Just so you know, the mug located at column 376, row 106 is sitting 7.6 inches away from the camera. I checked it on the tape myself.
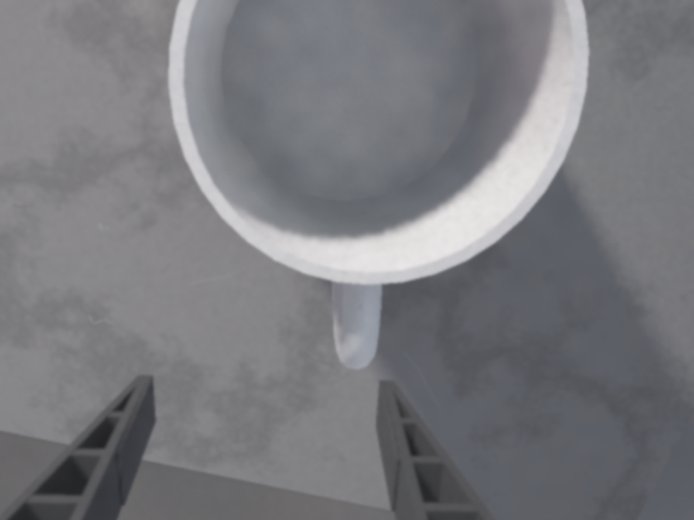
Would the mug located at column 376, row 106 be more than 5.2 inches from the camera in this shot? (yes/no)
Yes.

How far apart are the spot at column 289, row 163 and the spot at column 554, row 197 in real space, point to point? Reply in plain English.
3.3 inches

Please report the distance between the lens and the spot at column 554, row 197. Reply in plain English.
It's 8.2 inches away.

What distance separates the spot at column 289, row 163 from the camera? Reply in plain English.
7.7 inches from the camera.

